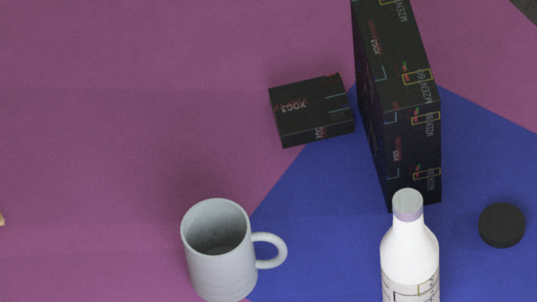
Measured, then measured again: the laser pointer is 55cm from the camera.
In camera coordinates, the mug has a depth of 227cm.
